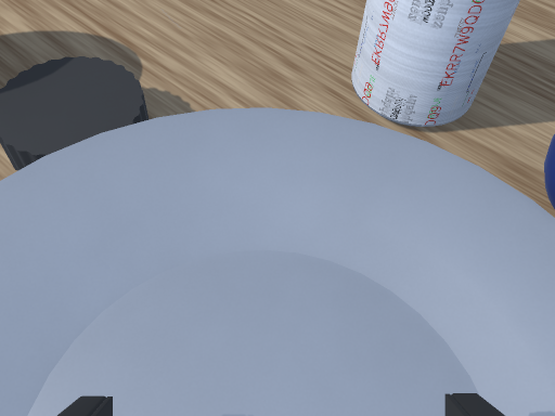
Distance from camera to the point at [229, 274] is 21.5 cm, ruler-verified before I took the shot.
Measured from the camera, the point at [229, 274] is 21.5 cm away.
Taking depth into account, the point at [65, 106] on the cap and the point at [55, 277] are 8.9 cm apart.
